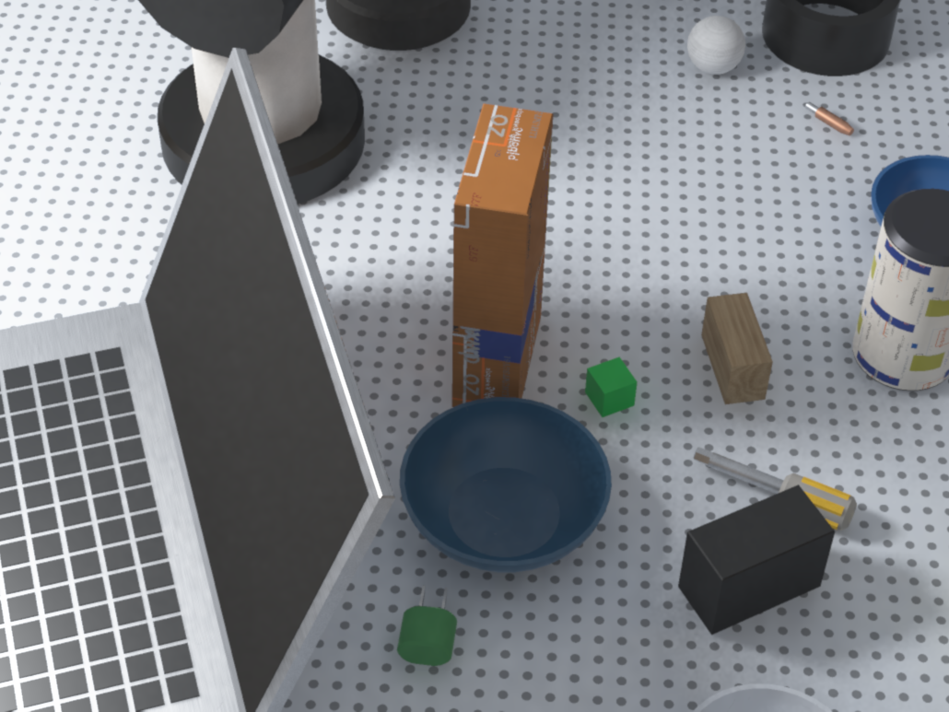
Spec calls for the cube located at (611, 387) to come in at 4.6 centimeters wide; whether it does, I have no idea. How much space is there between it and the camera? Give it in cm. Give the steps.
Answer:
Real size ≈ 3.2 cm
Edge pixels: (587, 395), (634, 378)
Apparent size = √((634 - 587)² + (395 - 378)²) = 50 px
Focal length ≈ 1870 px
Depth = focal length × real size / apparent size = 1870 × 3.2 / 50 = 119.7 cm
